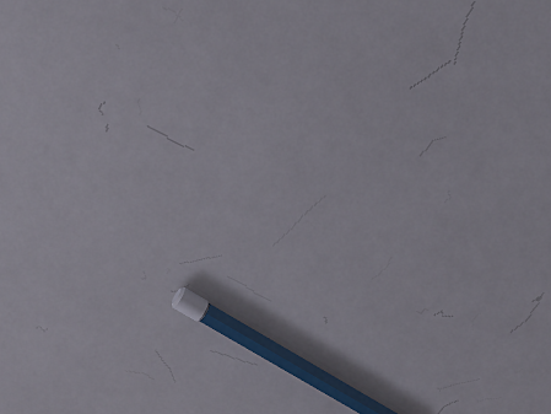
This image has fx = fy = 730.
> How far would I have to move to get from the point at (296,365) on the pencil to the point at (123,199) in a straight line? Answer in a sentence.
As the crow flies, the point at (296,365) on the pencil to the point at (123,199) is 8.2 centimetres.
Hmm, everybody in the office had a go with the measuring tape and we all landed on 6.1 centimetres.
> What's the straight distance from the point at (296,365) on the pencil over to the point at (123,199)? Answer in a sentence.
The distance from the point at (296,365) on the pencil to the point at (123,199) is 6.1 centimetres.
